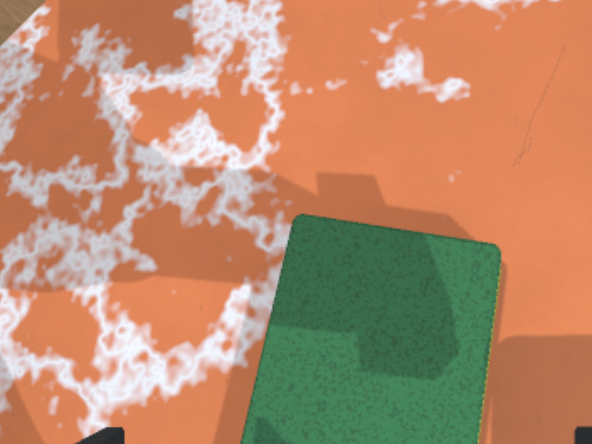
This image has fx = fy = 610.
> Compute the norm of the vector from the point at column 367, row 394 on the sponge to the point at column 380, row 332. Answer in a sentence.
Going straight from the point at column 367, row 394 on the sponge to the point at column 380, row 332 covers 1.8 cm.
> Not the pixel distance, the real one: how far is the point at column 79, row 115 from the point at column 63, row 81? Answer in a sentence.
Measured in 3D, the distance from the point at column 79, row 115 to the point at column 63, row 81 is 2.2 cm.
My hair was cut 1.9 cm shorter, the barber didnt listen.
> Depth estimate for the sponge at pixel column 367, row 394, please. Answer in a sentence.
The sponge at pixel column 367, row 394 has a depth from the camera of 18.4 cm.
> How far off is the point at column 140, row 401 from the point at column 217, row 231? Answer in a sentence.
The Euclidean distance from the point at column 217, row 231 to the point at column 140, row 401 measures 6.7 cm.
